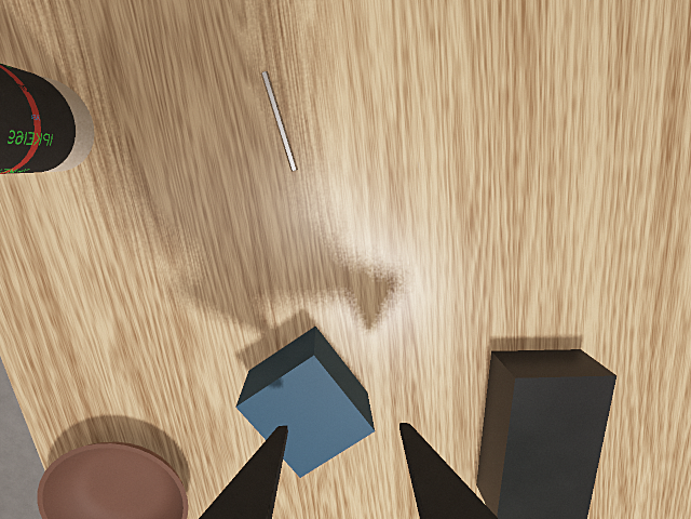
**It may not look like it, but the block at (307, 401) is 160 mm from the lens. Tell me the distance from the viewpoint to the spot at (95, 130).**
156 mm

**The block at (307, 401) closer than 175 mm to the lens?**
yes

